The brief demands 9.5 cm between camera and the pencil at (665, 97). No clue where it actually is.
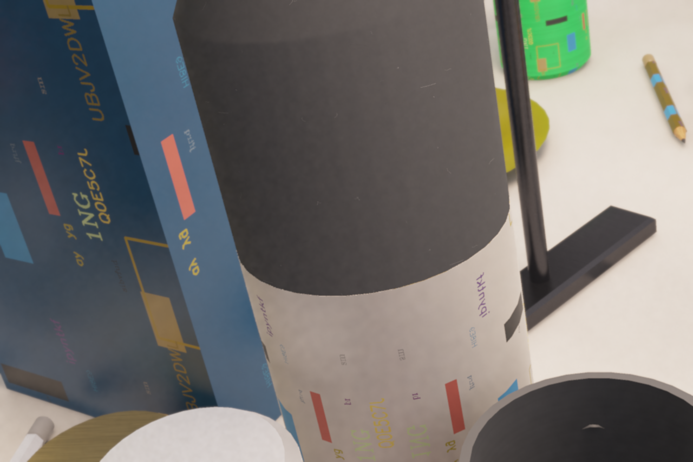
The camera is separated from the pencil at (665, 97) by 72.2 cm.
